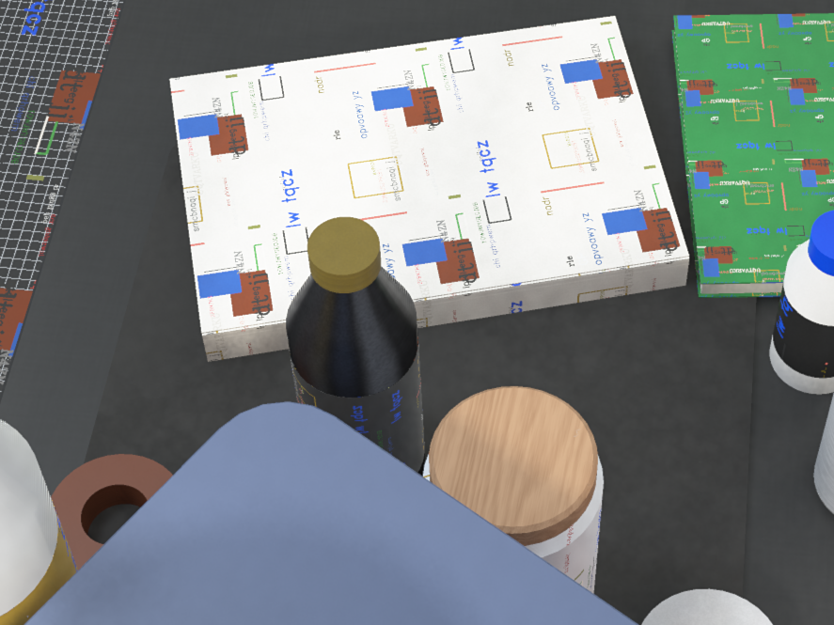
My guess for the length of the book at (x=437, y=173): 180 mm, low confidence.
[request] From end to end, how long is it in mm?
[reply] 247 mm
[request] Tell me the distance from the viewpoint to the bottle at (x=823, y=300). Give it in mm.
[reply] 929 mm
